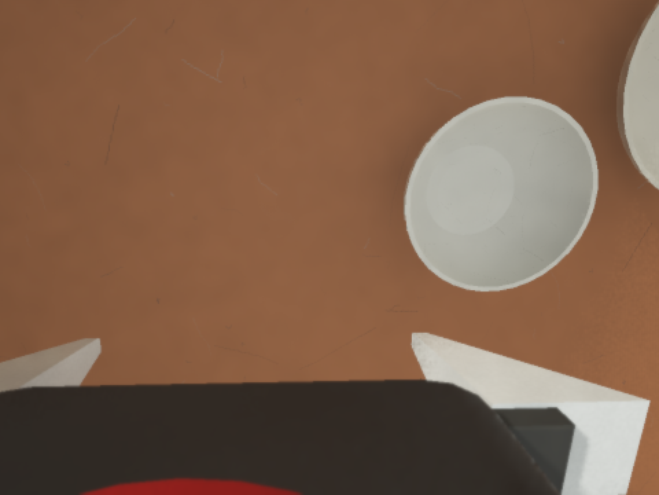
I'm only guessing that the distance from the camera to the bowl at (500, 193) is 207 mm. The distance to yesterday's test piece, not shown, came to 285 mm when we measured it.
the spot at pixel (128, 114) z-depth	244 mm
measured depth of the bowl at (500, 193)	287 mm
